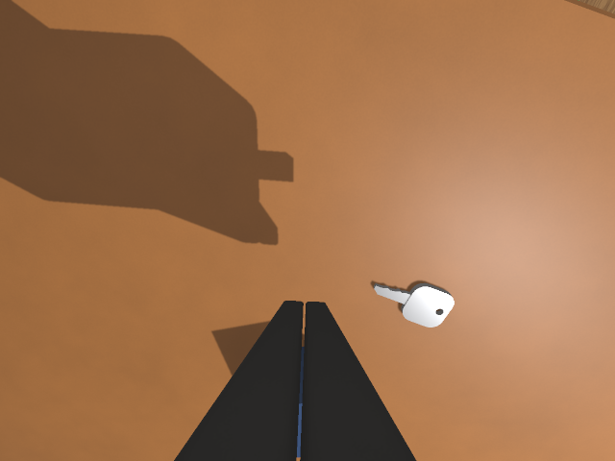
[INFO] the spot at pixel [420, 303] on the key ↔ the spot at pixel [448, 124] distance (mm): 89
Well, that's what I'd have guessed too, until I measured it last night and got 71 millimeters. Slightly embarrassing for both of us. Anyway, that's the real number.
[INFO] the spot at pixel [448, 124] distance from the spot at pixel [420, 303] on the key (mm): 71
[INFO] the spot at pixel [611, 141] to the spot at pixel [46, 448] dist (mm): 318
